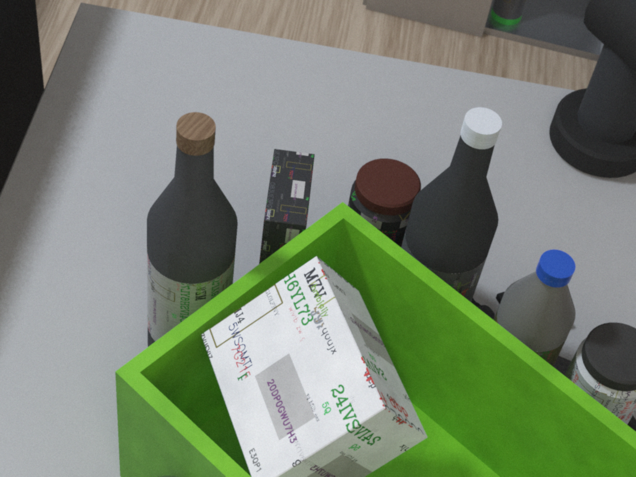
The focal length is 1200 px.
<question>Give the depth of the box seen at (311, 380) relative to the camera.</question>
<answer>35 in</answer>
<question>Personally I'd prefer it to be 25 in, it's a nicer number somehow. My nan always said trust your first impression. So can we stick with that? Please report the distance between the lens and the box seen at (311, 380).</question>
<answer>35 in</answer>
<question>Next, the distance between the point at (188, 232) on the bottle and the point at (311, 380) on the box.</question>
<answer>7 in</answer>
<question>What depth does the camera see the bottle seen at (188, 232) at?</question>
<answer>38 in</answer>
